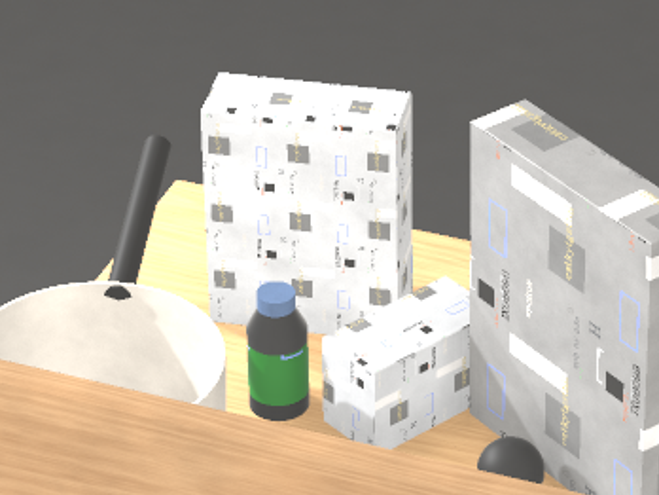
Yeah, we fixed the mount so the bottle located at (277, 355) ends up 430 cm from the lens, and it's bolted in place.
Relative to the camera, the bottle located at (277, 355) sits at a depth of 430 cm.
